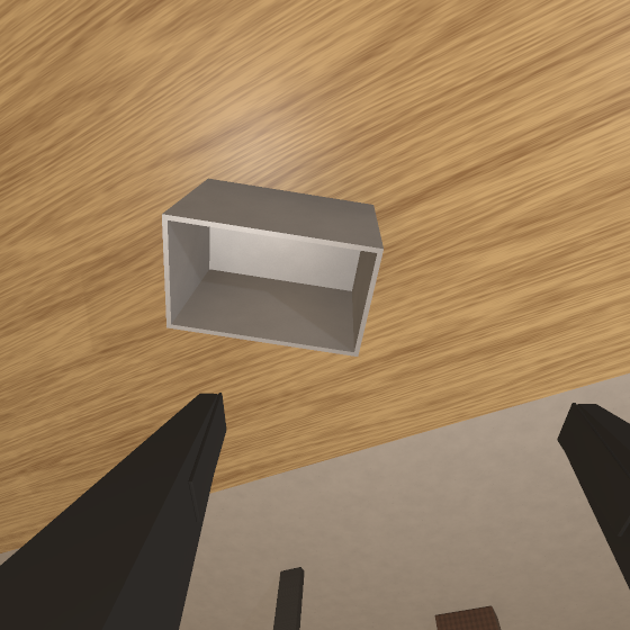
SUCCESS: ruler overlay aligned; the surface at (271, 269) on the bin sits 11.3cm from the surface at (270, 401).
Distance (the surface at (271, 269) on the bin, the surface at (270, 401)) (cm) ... 11.3
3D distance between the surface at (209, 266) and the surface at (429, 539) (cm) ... 184.2
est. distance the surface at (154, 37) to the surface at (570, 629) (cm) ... 279.2
